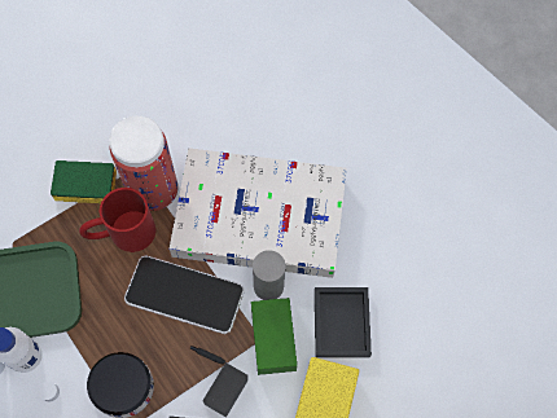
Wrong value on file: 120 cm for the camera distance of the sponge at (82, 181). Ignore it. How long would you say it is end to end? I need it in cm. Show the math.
Distance from the camera ~ 105.2 cm
Opposite edges: (52, 180), (114, 183)
Size in the image = sqrt((114 - 52)**2 + (183 - 180)**2) = 62 px
Focal length ~ 720 px
Real size = distance from the camera * size in the image / focal length = 105.2 * 62 / 720 = 9.1 cm
